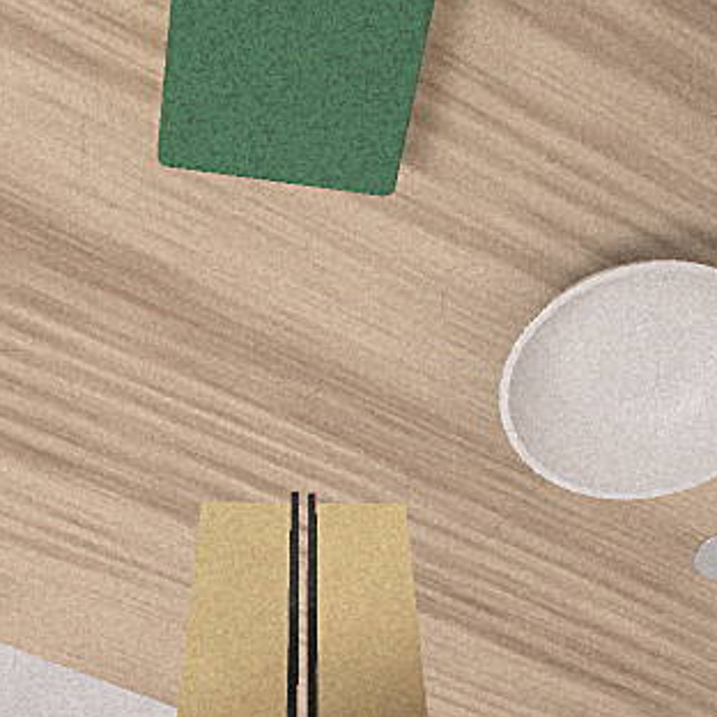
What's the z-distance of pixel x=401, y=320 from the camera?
That's 41.8 cm.
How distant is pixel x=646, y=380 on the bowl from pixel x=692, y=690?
Looks like 17.5 cm.
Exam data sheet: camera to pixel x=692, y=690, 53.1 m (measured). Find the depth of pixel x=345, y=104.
Maybe 33.9 cm.
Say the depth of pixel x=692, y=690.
About 53.1 cm, going by the photo. Is 53.1 m a typo?
